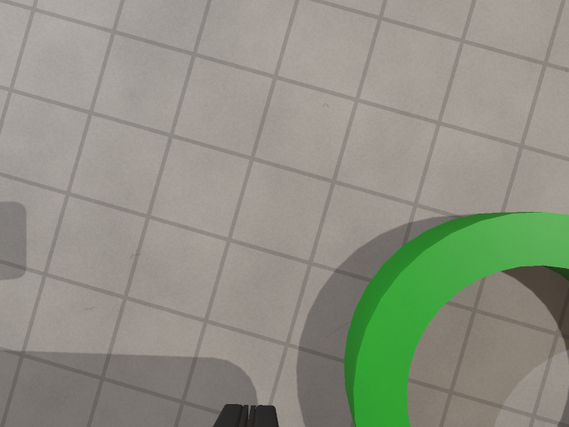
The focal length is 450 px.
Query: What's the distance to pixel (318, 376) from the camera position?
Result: ~15.5 centimetres
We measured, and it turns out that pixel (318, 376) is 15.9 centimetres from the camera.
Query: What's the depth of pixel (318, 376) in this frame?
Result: 15.9 centimetres
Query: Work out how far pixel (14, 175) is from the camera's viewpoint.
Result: ~16.1 centimetres
